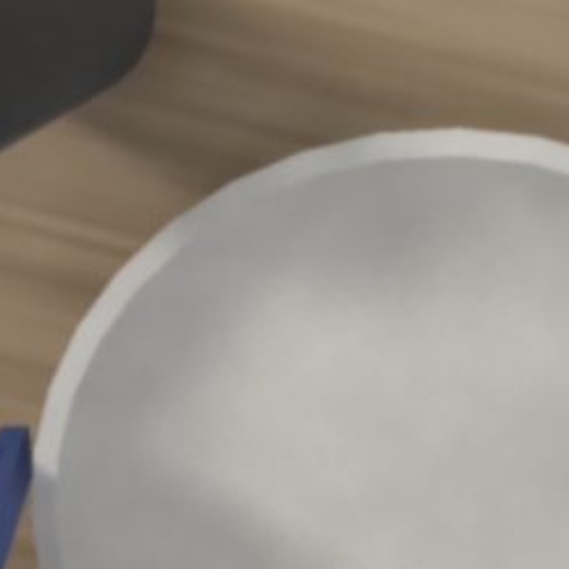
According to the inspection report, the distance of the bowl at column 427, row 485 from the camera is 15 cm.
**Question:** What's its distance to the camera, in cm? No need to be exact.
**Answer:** I'll go with the given 15 cm.

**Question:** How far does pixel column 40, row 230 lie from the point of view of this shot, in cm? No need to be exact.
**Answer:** 14 cm.

